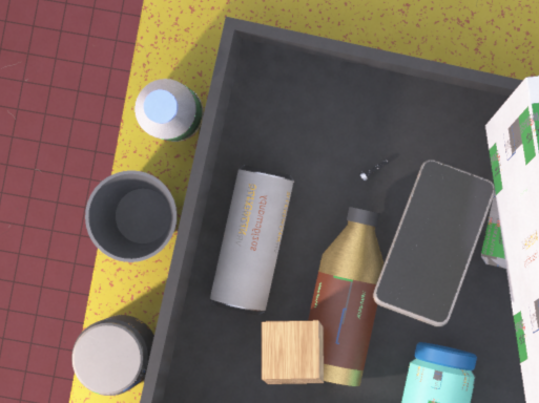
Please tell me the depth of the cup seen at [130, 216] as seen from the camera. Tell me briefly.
I'd say 2.2 meters.

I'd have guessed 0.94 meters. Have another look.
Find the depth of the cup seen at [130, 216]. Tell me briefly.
I'd estimate 2.2 meters.

